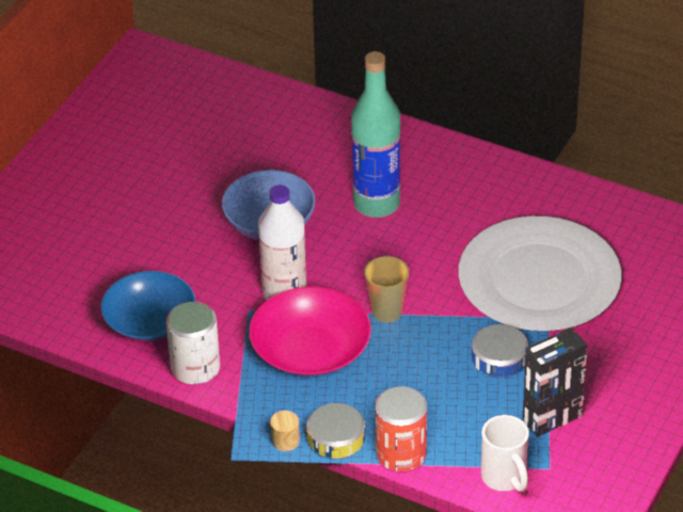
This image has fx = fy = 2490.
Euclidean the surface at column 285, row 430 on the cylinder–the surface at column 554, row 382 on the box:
1.3 ft
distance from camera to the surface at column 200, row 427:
15.7 ft
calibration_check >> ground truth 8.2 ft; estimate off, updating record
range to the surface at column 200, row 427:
8.2 ft
